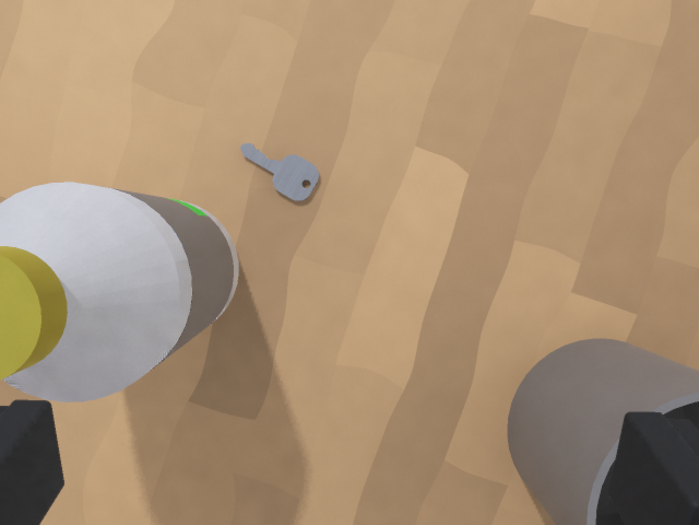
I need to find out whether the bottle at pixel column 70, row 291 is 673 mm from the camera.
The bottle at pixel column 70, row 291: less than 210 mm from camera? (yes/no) Yes
